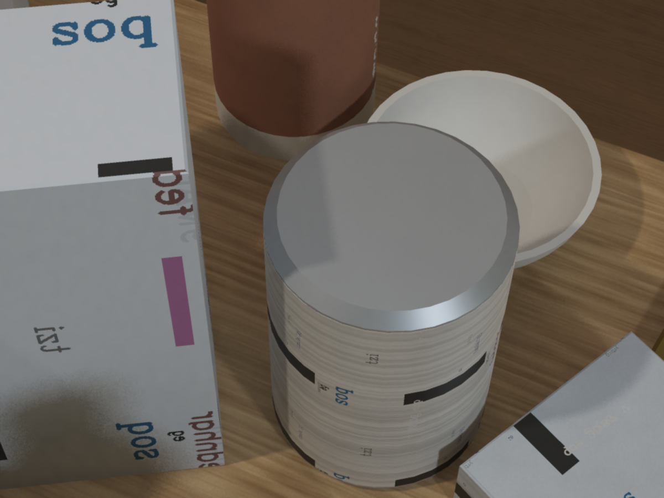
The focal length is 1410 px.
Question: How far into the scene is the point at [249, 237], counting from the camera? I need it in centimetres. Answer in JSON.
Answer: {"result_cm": 53.3}

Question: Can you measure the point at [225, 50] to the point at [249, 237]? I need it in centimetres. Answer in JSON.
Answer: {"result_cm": 7.1}

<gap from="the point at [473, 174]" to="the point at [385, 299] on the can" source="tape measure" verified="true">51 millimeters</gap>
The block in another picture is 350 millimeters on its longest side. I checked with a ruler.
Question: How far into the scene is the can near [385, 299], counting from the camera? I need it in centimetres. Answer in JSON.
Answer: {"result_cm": 39.2}

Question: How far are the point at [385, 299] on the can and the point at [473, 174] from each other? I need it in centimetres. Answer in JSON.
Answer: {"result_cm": 5.1}

